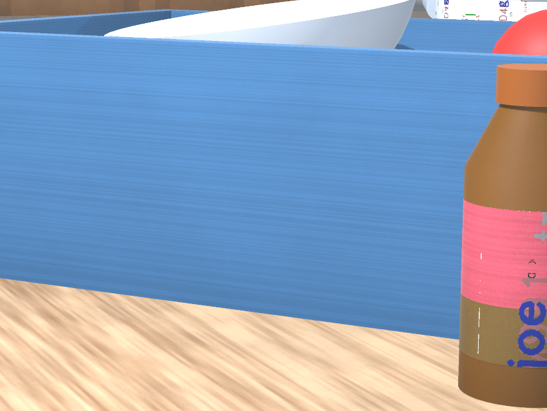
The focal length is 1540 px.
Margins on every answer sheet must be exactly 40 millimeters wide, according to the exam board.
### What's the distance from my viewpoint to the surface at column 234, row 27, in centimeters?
89.2

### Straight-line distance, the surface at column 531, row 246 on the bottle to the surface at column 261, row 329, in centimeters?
15.8

